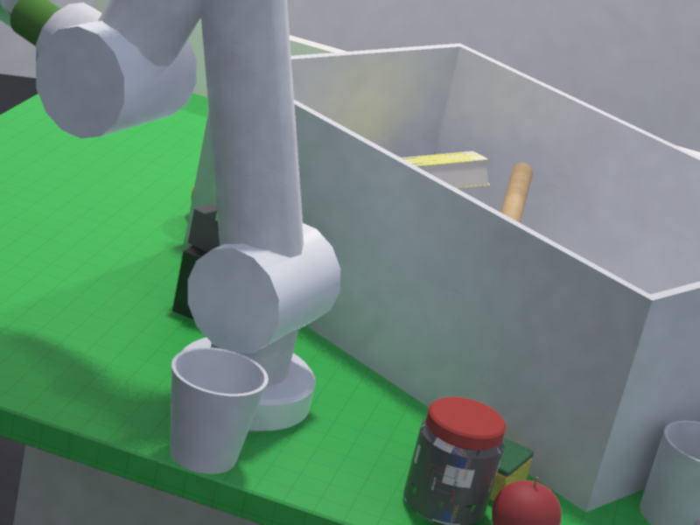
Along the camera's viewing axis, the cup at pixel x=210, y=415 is 1.43 m out.
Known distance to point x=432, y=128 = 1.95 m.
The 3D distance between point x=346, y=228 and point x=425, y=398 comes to 0.18 m.
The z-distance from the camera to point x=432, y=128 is 1.95 m.
